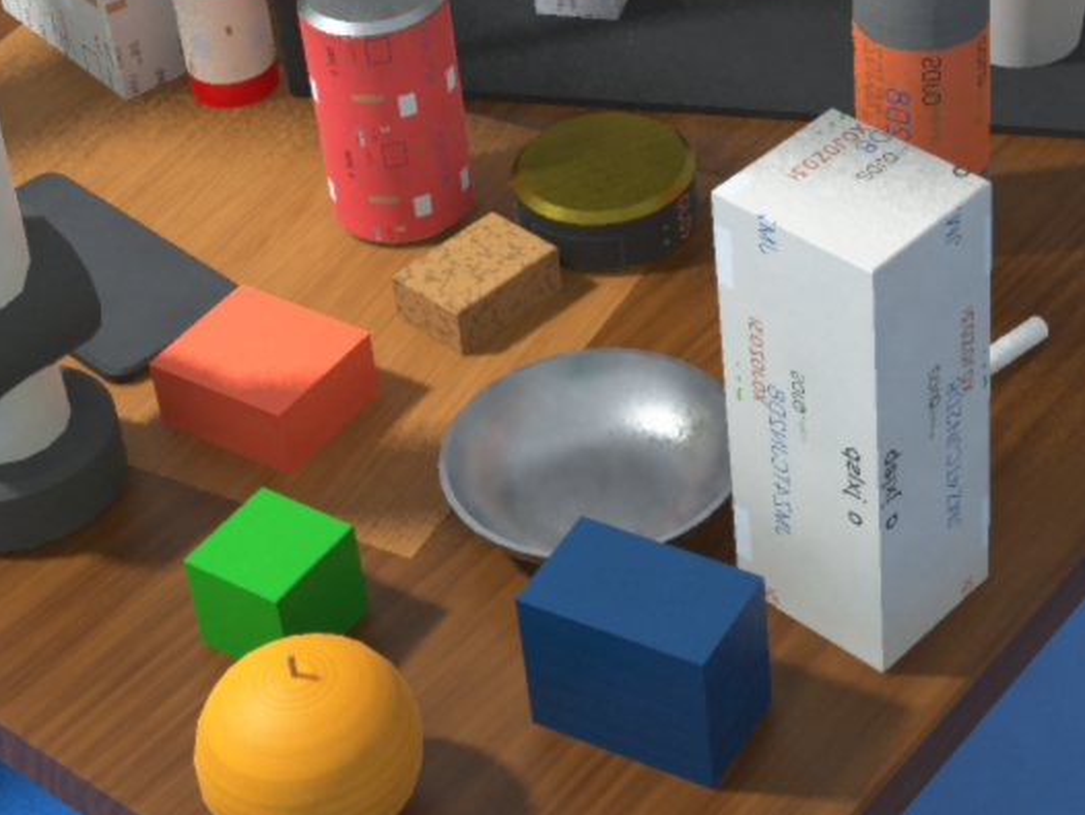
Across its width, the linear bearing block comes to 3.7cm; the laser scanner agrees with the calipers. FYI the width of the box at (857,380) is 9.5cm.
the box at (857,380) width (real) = 9.5cm
